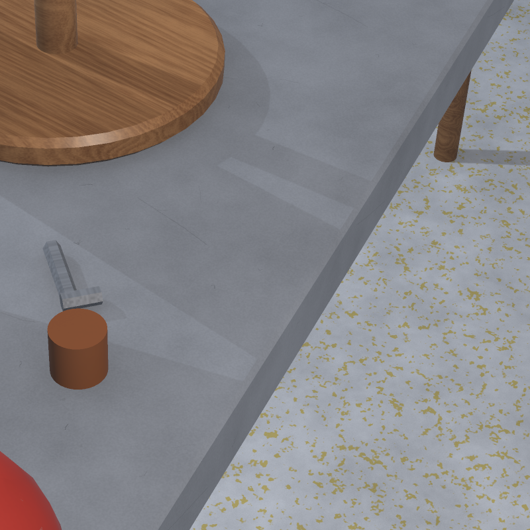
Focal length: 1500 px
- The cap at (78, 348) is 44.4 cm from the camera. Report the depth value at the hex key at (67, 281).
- Around 48.5 cm
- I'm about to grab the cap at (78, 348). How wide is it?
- Around 1.8 cm
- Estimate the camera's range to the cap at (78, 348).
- 44.4 cm
